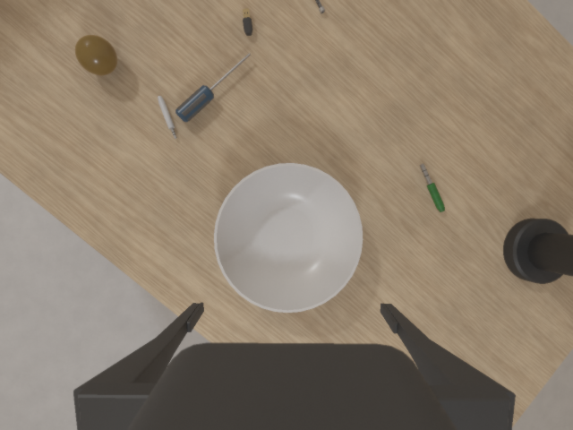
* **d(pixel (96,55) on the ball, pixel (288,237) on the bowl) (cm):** 30.6
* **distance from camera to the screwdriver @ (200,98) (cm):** 37.7
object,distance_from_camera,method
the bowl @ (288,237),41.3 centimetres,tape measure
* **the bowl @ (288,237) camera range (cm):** 41.3
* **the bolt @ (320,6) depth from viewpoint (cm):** 41.4
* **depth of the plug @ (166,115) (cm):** 39.4
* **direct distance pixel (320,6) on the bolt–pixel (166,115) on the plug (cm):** 24.9
